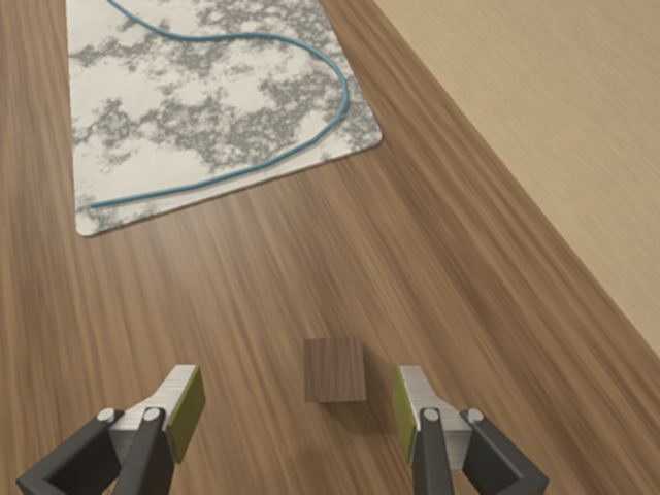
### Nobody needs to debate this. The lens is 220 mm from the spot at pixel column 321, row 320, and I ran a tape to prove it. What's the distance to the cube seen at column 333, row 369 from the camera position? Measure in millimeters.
178 mm.

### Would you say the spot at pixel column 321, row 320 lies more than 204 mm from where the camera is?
Yes.

